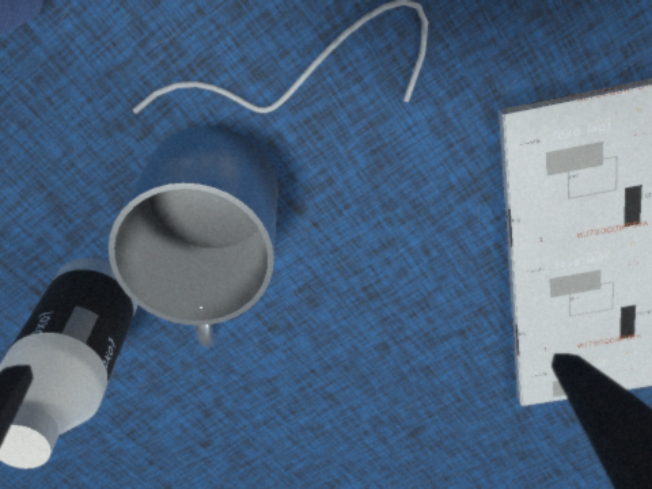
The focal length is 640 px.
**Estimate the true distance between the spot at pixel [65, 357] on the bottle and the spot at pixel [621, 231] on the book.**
Roughly 13.4 inches

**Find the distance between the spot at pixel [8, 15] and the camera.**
Roughly 11.7 inches

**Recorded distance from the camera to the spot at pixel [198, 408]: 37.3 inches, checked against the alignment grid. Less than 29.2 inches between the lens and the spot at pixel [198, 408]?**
No

